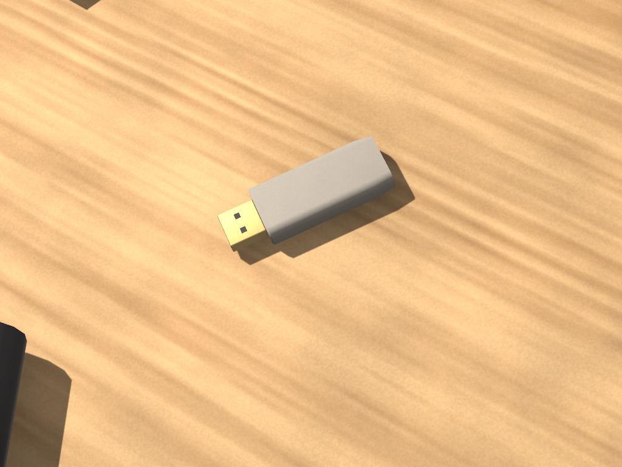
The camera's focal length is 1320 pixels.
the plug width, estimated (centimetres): 1.9
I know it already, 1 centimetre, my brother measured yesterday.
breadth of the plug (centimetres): 1
